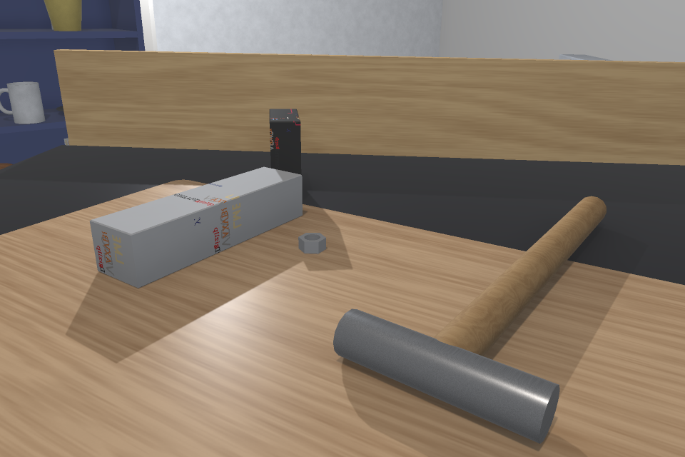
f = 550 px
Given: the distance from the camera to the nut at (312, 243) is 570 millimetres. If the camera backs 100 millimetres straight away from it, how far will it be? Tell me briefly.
That comes to 670 millimetres.

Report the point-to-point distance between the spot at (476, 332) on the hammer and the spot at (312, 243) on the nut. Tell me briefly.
I get 234 millimetres.

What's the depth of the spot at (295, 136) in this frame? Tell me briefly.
The camera is 704 millimetres from the spot at (295, 136).

